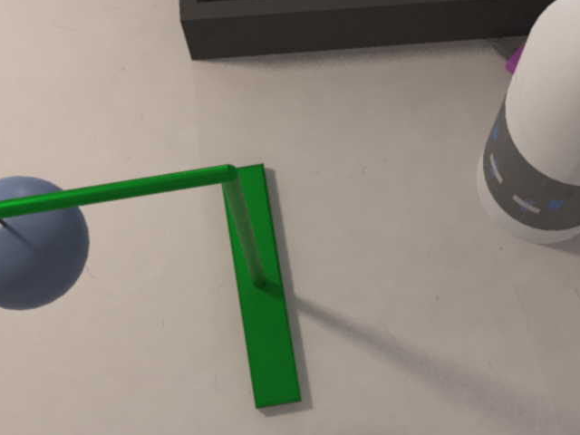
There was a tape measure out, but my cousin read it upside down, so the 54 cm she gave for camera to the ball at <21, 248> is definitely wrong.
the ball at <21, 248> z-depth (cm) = 64.3
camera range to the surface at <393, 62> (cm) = 93.1
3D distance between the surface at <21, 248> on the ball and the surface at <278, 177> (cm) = 30
